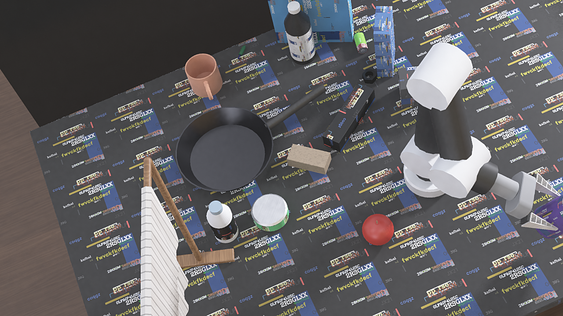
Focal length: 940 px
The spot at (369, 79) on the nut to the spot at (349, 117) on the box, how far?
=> 0.14 metres.
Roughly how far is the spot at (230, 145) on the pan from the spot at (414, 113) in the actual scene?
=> 0.46 metres.
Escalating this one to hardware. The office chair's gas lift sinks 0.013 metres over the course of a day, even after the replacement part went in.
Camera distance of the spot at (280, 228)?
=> 2.17 metres.
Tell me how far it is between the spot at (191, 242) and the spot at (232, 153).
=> 0.31 metres.
